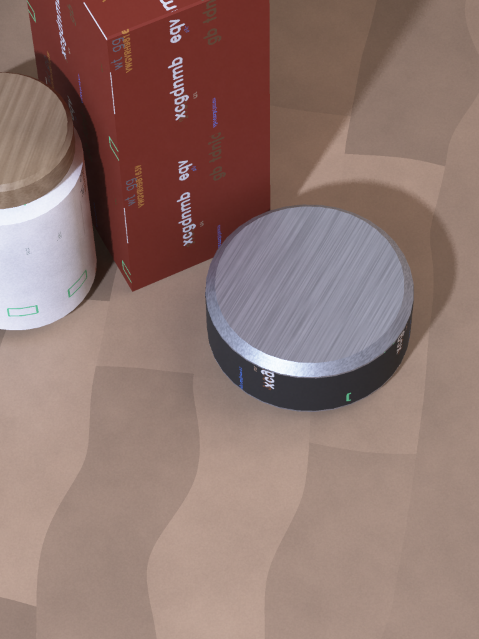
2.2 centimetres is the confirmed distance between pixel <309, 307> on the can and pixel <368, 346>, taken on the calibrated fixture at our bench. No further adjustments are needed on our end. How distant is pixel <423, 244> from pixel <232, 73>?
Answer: Measured point to point, pixel <232, 73> and pixel <423, 244> are 10.4 centimetres apart.
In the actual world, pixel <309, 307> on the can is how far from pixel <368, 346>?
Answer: Between pixel <309, 307> on the can and pixel <368, 346>, the distance is 2.2 centimetres.
